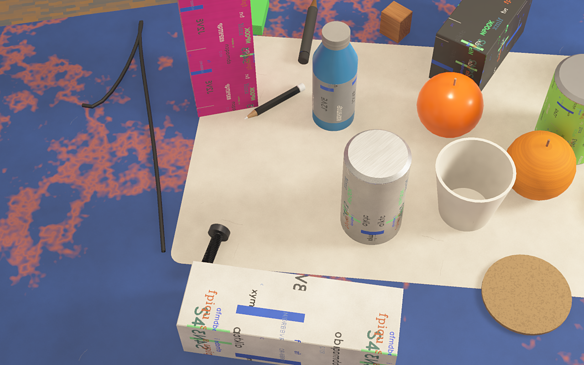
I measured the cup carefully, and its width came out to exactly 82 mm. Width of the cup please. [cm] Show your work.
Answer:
Actual size ≈ 8.2 cm (given)
No estimate is needed, so the answer is 8.2 cm.
